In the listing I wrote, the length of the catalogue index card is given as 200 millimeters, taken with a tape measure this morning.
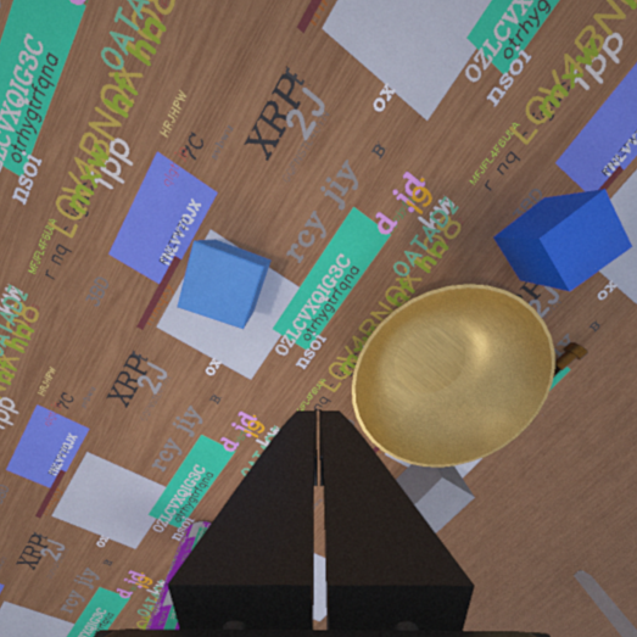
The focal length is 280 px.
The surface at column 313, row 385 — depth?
Close to 326 millimeters.
